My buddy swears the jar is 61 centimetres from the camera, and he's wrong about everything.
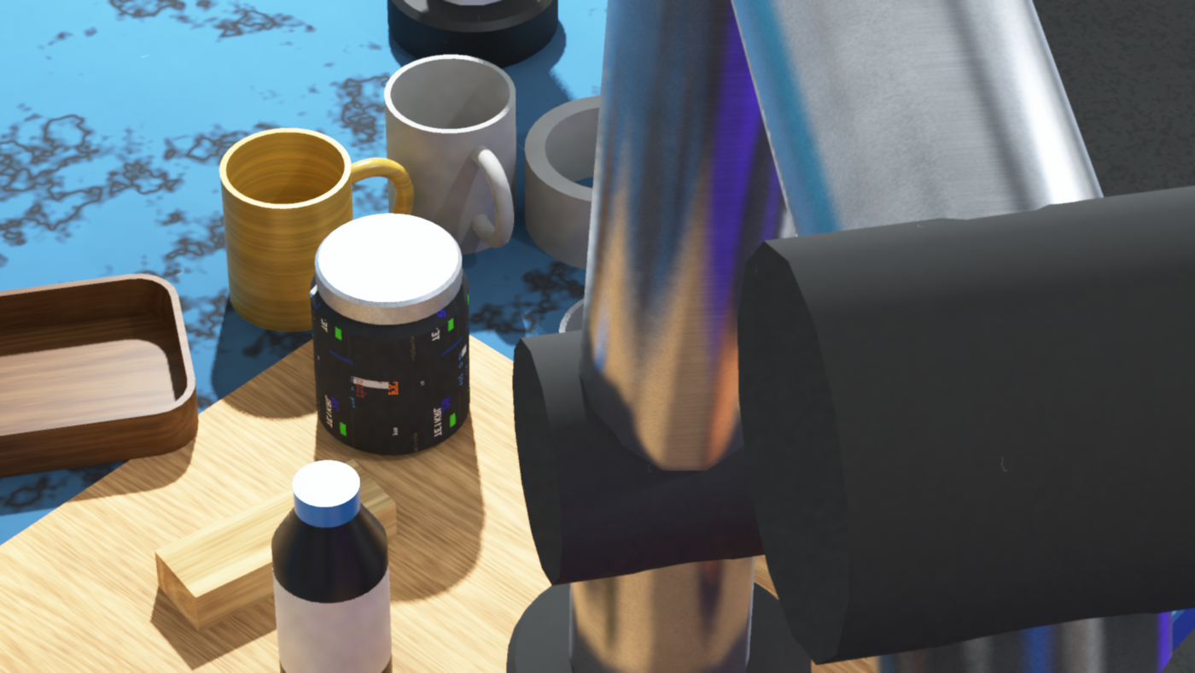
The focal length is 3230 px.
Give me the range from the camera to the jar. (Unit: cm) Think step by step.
Physical size ≈ 7.8 cm
Edge pixels: (313, 336), (469, 332)
Size in the image = √((469 - 313)² + (336 - 332)²) = 156 px
Depth = focal length × physical size / size in the image = 3230 × 7.8 / 156 = 161.5 cm
